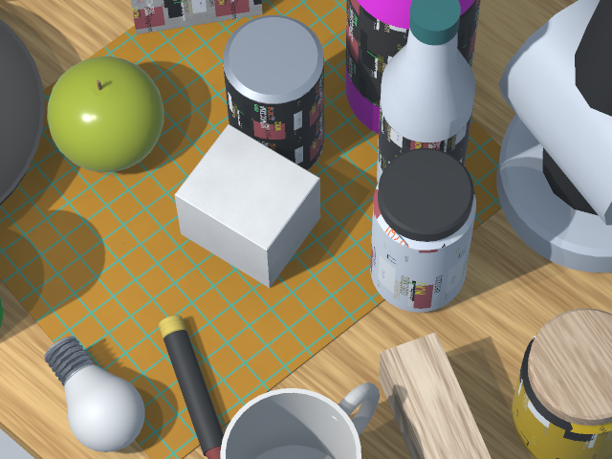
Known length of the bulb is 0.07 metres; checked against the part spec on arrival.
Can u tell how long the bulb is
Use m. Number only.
0.07
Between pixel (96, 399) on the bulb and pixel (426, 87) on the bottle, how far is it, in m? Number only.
0.24
